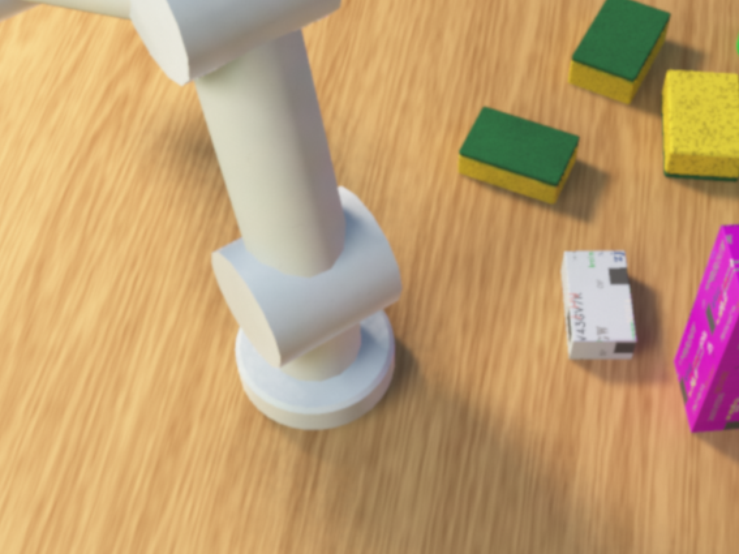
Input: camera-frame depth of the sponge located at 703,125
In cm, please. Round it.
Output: Roughly 114 centimeters
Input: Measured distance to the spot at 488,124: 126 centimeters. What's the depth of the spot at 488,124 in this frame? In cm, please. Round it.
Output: 126 centimeters
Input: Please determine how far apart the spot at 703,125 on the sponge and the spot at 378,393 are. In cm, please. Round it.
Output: Roughly 44 centimeters
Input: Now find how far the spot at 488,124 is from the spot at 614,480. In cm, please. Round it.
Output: Roughly 40 centimeters
